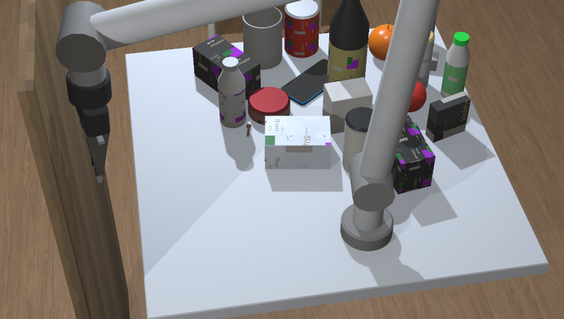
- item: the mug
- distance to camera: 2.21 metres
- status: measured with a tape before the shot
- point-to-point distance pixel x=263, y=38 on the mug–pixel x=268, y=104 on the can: 0.18 metres
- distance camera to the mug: 2.21 metres
